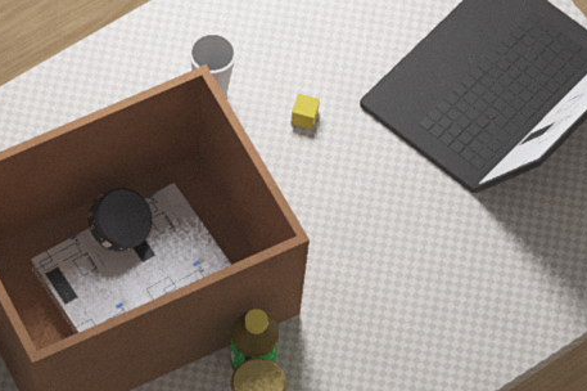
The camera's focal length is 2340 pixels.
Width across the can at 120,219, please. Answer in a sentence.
The can at 120,219 measures 0.09 m across.
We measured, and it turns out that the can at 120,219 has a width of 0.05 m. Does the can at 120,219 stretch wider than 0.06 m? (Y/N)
N.
